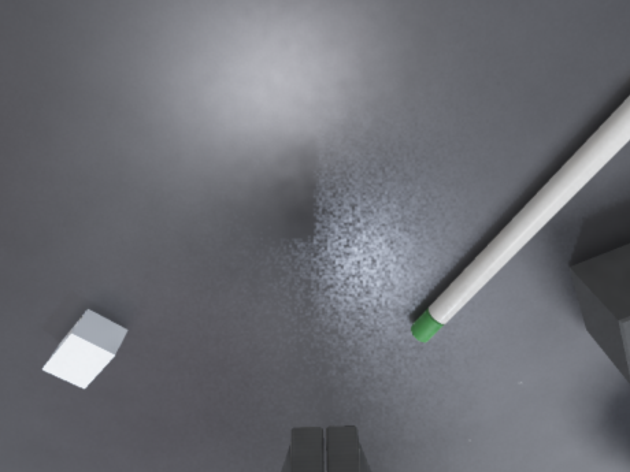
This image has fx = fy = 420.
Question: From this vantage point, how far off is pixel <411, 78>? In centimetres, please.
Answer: about 12 cm

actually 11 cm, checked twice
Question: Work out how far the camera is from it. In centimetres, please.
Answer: 11 cm

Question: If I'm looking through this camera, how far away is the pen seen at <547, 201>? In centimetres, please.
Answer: about 12 cm

